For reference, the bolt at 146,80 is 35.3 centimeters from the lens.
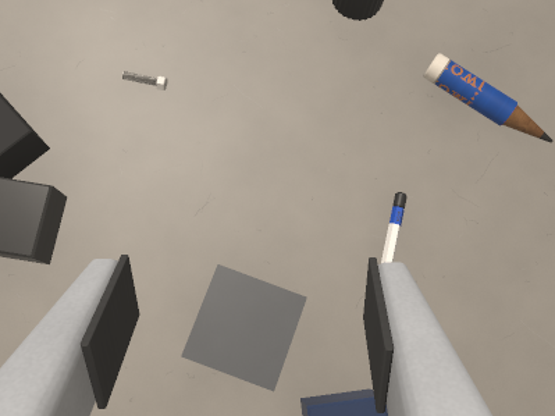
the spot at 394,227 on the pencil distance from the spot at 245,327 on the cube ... 11.6 centimeters
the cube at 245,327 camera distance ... 27.8 centimeters
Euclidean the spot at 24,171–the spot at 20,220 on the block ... 4.8 centimeters
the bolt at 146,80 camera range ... 35.3 centimeters
